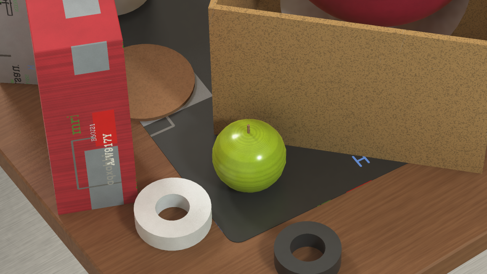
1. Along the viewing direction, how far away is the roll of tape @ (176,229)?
~160 centimeters
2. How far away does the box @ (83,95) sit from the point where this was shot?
~153 centimeters
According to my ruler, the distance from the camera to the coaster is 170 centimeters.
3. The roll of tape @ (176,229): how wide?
~7 centimeters
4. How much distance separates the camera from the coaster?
170 centimeters
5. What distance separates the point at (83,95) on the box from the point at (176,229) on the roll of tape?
~16 centimeters
